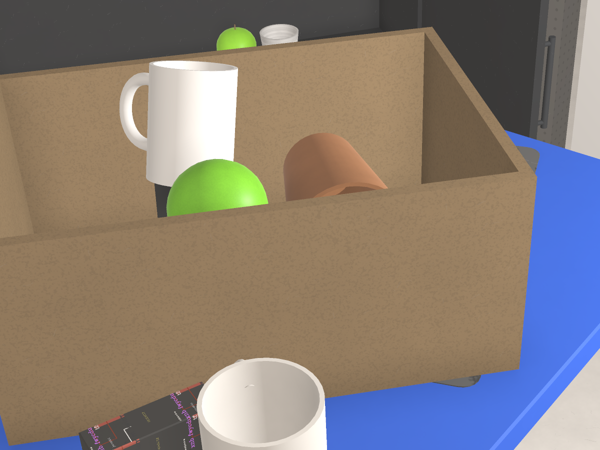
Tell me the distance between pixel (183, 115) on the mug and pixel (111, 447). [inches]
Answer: Approx. 10.1 inches
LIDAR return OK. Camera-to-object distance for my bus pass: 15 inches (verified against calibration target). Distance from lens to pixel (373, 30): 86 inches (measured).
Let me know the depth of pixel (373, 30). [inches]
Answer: 86 inches
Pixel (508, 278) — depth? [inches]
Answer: Approx. 29 inches
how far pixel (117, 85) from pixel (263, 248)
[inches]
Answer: Approx. 10.5 inches
